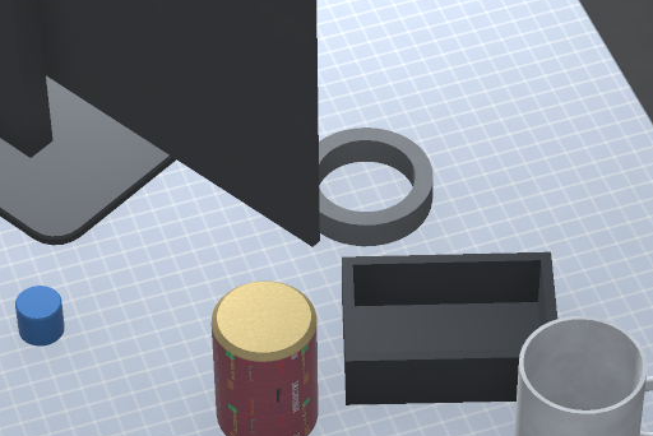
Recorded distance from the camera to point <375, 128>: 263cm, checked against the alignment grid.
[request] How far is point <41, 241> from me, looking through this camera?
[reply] 254cm
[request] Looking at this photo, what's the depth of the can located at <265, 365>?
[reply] 230cm
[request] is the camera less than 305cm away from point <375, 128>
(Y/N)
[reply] Y
